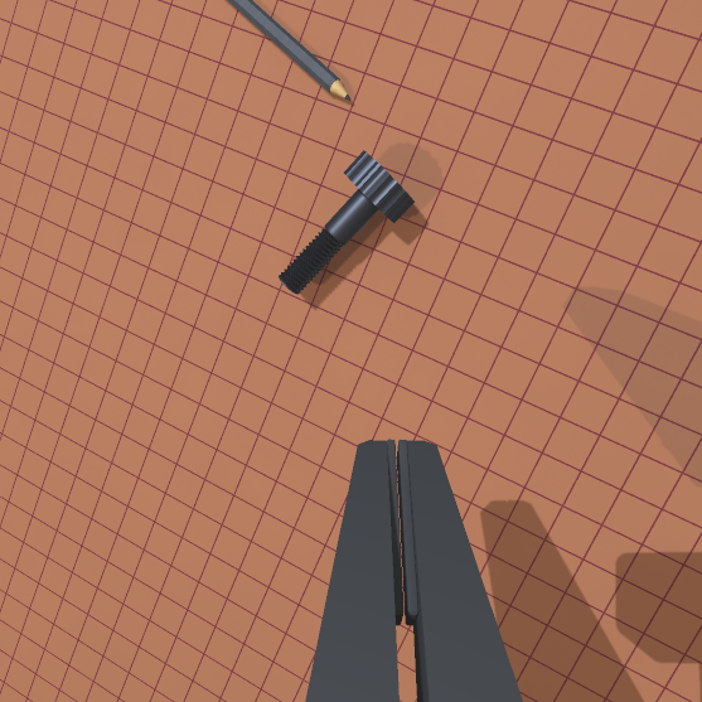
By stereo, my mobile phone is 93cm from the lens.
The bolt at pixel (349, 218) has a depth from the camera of 22cm.
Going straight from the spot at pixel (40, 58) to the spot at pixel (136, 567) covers 26cm.
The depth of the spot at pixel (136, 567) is 28cm.
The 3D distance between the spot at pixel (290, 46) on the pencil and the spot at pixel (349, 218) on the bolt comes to 8cm.
